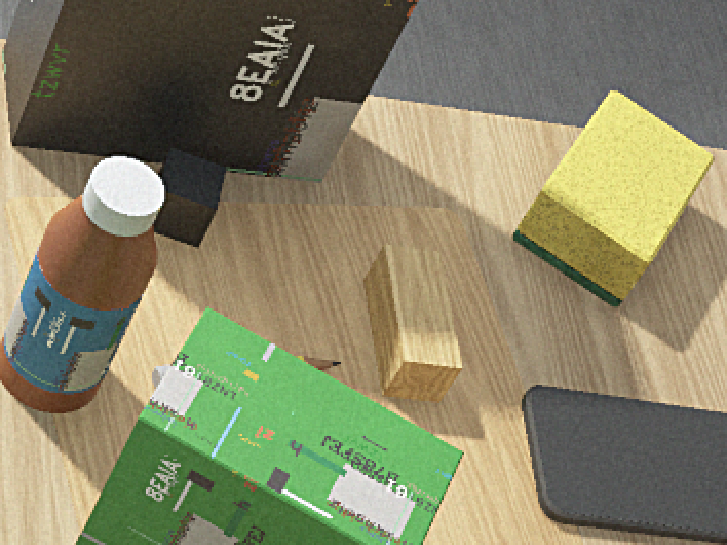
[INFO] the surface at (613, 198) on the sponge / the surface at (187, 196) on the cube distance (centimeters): 22.5
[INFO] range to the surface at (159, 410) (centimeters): 72.9
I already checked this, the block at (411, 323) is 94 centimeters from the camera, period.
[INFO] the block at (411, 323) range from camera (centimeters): 94
